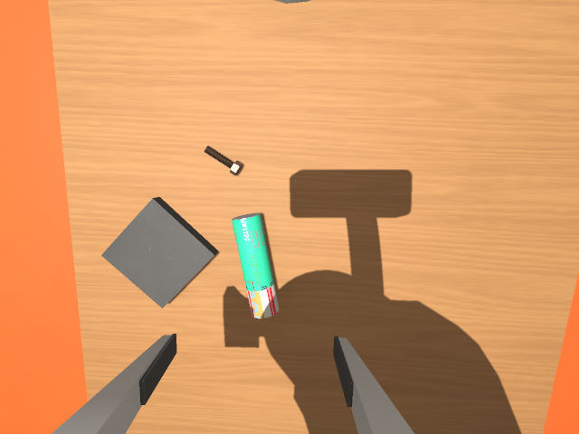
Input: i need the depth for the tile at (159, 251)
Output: About 176 millimetres.
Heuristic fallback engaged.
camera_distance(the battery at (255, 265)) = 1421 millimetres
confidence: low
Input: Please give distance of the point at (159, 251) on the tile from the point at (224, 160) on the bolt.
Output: About 72 millimetres.
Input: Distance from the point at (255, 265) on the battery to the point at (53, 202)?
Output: About 142 millimetres.
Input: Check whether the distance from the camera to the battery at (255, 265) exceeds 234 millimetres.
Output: No.
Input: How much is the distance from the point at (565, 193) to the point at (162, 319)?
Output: About 281 millimetres.
